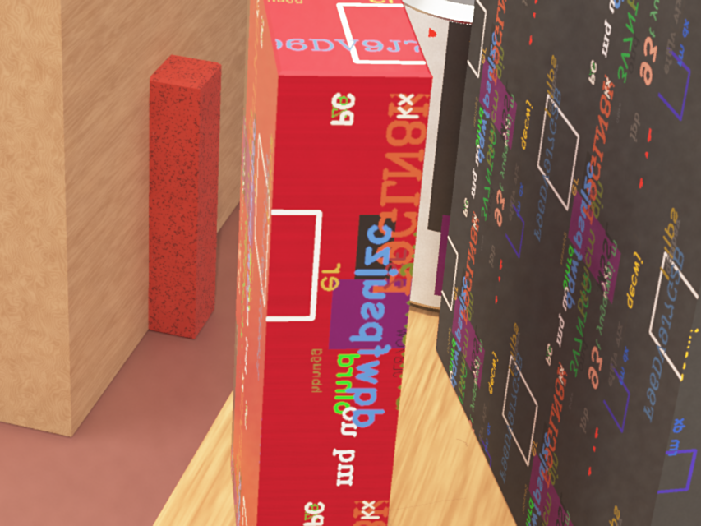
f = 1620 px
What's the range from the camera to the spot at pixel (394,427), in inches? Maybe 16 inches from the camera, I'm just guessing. I'd estimate 15.9 inches.
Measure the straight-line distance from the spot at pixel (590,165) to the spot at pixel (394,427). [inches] Approximately 3.4 inches.
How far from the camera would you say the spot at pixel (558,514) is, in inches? Approximately 18.2 inches.
